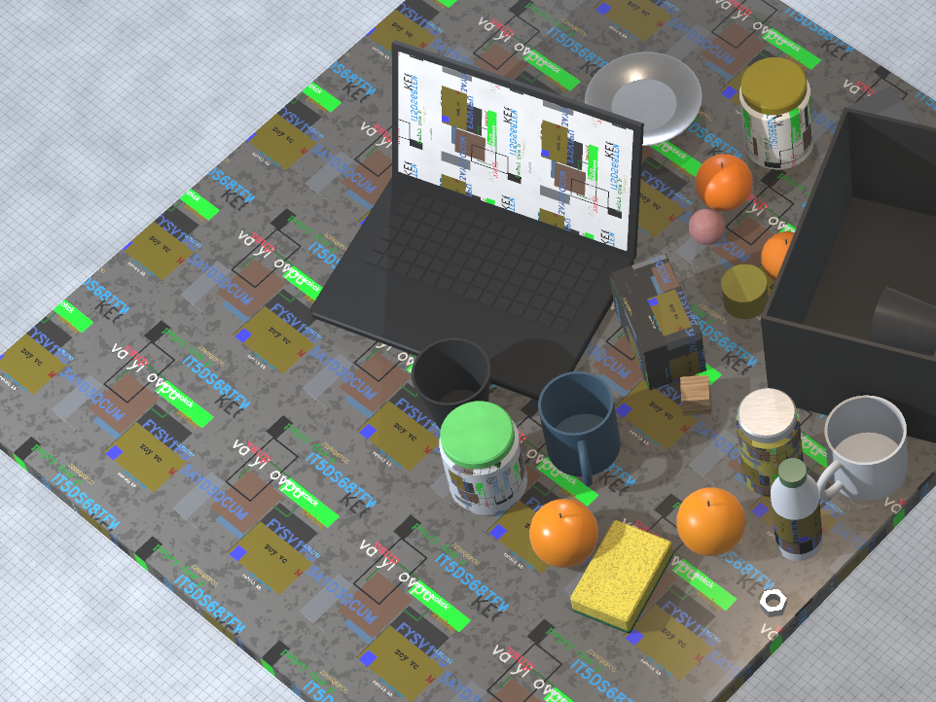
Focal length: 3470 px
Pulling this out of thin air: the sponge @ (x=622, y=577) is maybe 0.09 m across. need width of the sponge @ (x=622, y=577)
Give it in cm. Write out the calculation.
Distance: about 379.3 cm
Endpoints: (592, 560), (652, 593)
Size in pixels = sqrt((652 - 592)^2 + (593 - 560)^2) = 68 px
Real size = distance * size in pixels / focal length = 379.3 * 68 / 3470 = 7.4 cm
